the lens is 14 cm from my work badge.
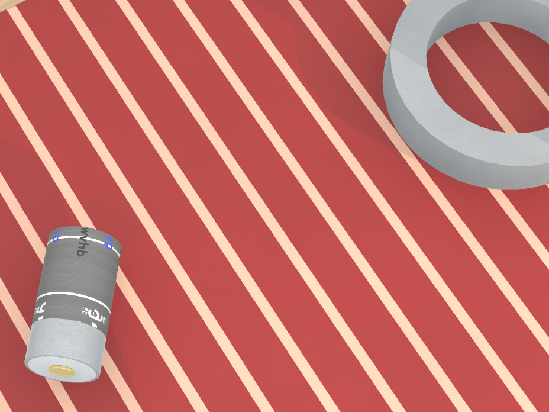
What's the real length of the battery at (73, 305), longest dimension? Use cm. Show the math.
Depth ≈ 62.1 cm
Edges: (59, 381), (87, 227)
Size in pixels = √((87 - 59)² + (381 - 227)²) = 157 px
Focal length ≈ 1430 px
Actual size = depth · size in pixels / focal length = 62.1 · 157 / 1430 = 6.8 cm
